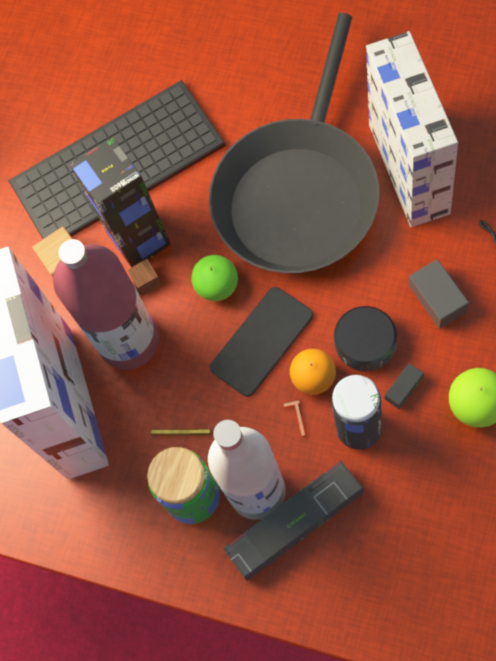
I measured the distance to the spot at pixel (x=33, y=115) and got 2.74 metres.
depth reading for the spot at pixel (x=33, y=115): 2.74 metres.
